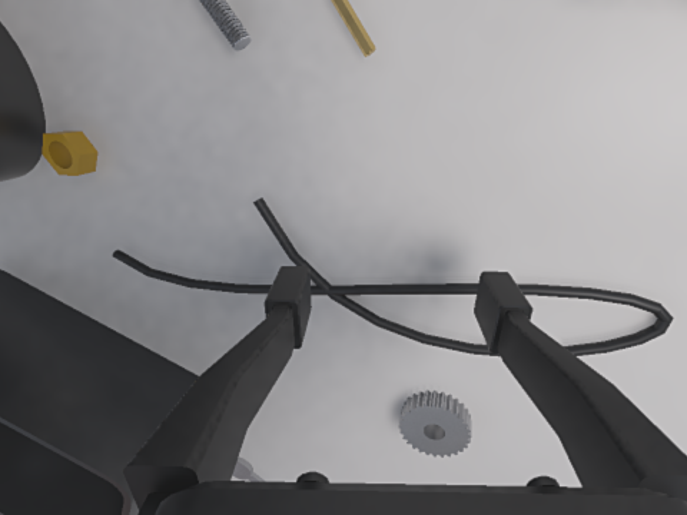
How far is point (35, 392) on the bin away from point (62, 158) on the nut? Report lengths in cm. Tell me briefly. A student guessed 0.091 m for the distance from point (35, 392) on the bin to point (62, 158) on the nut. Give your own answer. Roughly 11.9 cm in a straight line.
